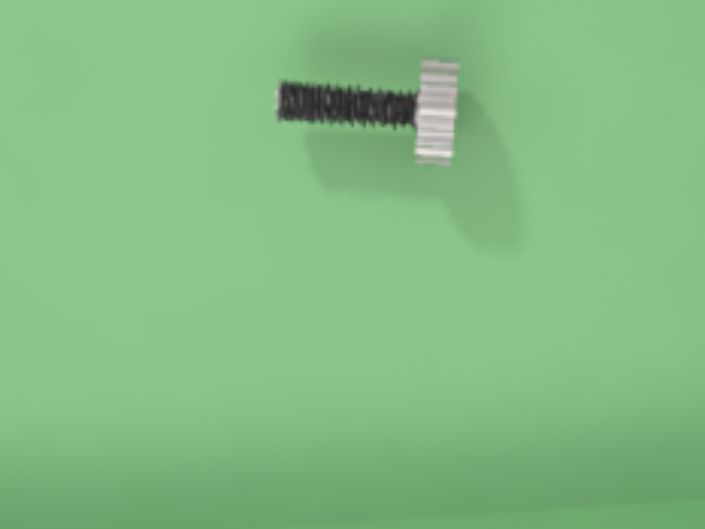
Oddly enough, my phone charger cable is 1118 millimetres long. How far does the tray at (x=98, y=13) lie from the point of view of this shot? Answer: 237 millimetres.
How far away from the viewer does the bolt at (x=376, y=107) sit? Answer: 225 millimetres.
